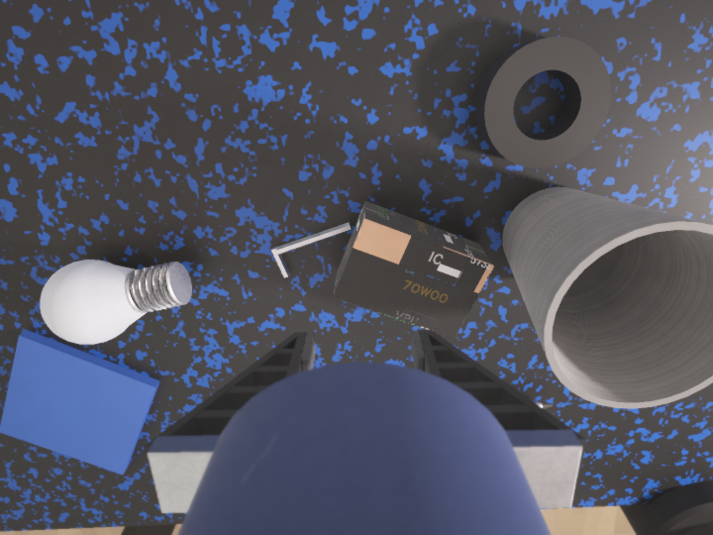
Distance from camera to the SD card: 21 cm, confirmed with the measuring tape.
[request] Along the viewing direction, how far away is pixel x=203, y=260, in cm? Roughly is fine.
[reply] 27
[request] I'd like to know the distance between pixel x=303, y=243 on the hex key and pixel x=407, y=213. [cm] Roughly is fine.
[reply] 6
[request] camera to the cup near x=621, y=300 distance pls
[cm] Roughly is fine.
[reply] 23
